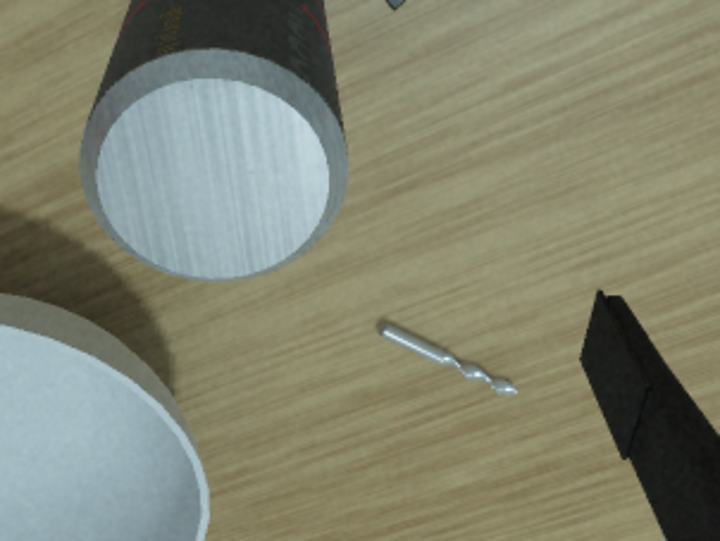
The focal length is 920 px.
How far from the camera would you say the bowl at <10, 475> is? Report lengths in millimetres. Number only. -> 401
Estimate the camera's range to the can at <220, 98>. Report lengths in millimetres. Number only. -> 164
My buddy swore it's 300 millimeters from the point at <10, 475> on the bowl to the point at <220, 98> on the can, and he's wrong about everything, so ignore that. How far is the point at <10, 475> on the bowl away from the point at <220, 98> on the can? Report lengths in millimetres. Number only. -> 296
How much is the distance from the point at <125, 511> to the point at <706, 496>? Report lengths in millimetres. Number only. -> 323
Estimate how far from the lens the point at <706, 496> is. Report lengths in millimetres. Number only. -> 114
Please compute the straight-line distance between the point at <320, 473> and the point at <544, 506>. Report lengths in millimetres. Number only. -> 104
